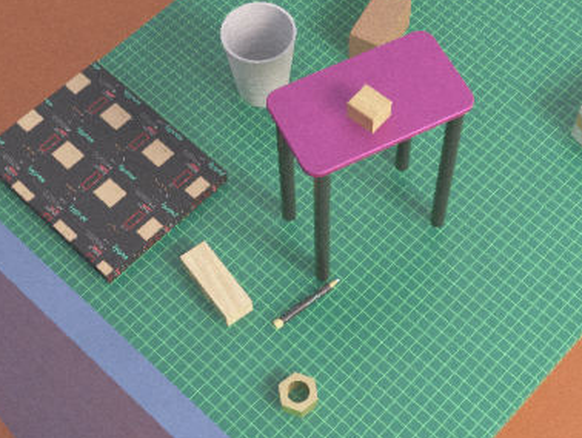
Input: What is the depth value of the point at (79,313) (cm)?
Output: 64.4
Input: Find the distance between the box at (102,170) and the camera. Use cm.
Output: 135.6
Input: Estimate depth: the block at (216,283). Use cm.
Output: 128
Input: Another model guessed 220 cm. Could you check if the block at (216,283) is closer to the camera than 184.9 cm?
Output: Yes
